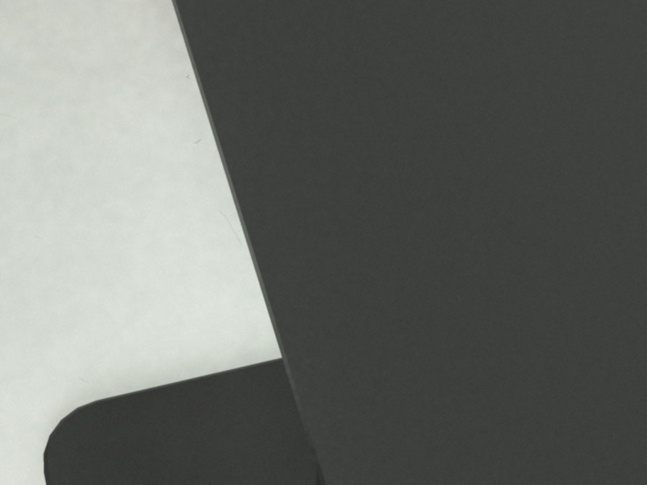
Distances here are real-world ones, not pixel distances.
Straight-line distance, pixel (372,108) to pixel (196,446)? 32.1 cm
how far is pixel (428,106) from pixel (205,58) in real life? 23.8 cm
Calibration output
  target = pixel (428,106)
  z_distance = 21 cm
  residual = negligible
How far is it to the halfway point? 10.5 cm
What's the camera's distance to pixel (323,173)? 29.7 cm
